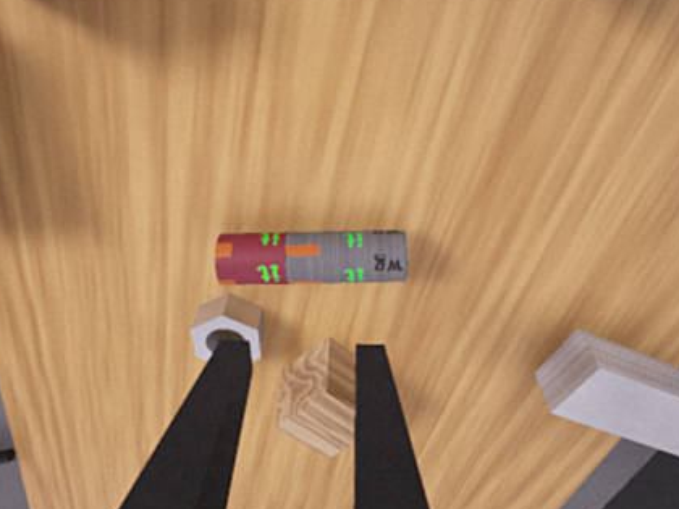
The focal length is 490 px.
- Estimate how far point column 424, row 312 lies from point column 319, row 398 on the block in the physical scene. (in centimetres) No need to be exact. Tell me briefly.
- About 5 centimetres.
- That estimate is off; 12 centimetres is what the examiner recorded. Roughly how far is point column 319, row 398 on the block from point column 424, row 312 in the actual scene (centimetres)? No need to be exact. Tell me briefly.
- 12 centimetres
